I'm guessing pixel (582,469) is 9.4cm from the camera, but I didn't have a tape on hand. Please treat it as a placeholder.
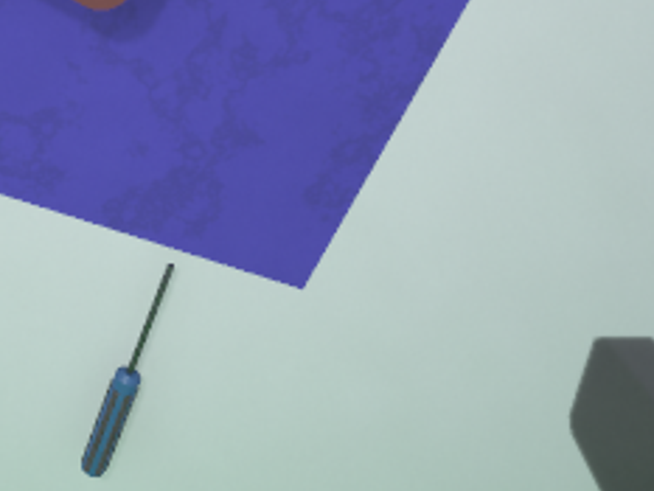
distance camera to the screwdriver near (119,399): 45.1cm
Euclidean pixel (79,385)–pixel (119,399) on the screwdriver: 2.6cm
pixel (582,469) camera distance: 54.1cm
